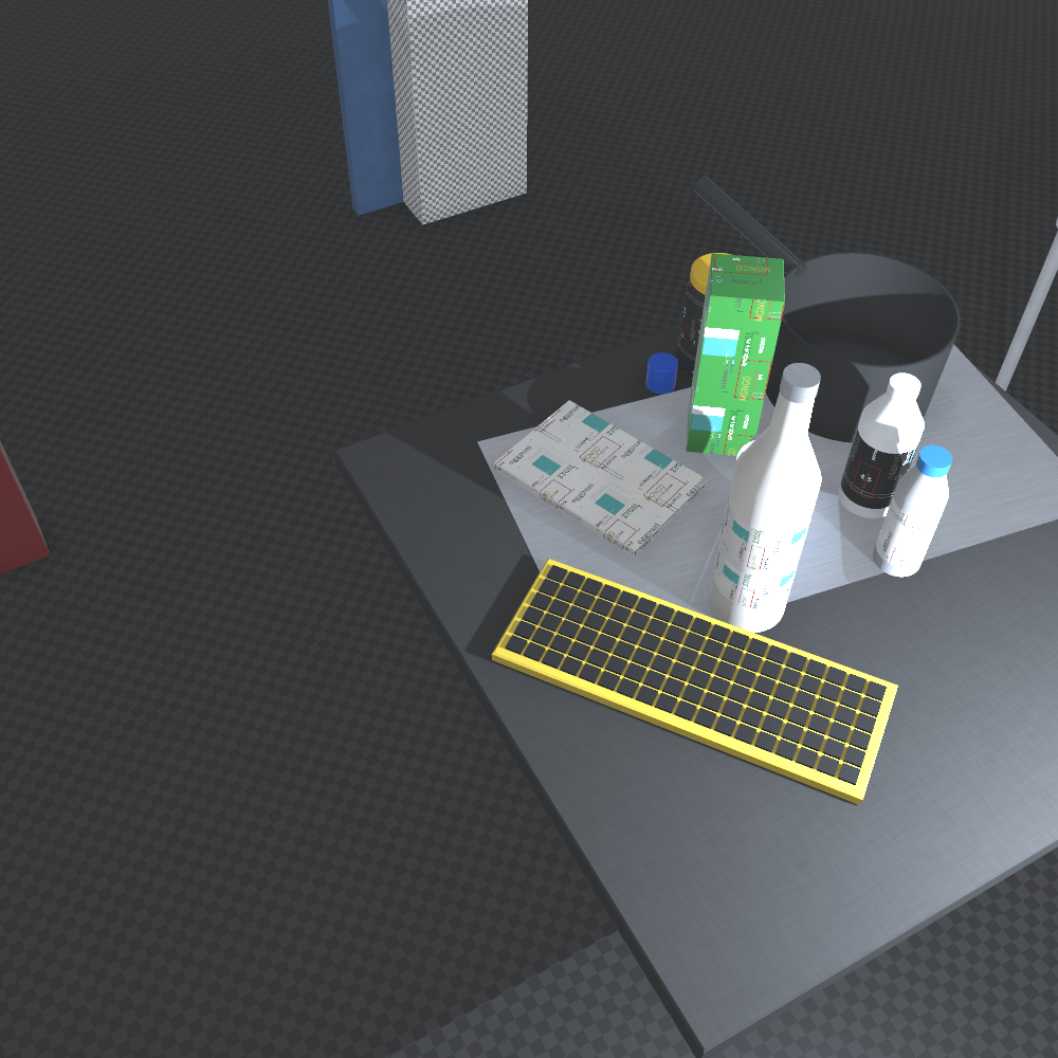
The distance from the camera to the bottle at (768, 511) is 101.9cm.
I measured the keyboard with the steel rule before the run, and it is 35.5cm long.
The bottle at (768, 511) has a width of 7.3cm.
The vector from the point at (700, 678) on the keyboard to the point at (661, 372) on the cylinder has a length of 40.4cm.
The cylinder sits 134.6cm from the camera.
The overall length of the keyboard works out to 35.5cm.
